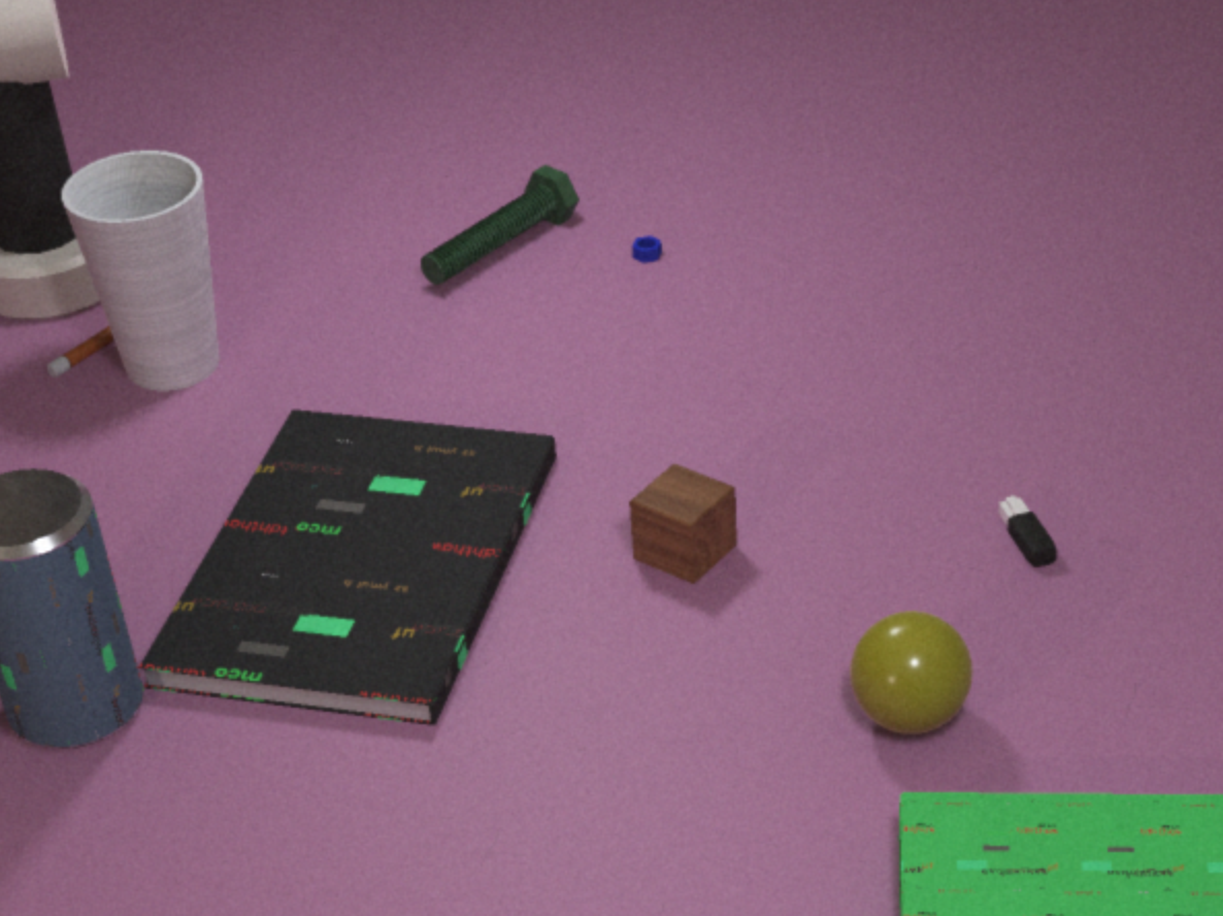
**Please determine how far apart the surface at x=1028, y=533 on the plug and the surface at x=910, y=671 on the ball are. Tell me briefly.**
Estimated: 16.3 cm.

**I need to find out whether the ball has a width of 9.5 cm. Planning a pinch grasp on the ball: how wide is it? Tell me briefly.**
About 5.5 cm across.

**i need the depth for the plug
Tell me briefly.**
Its depth is about 118 cm.

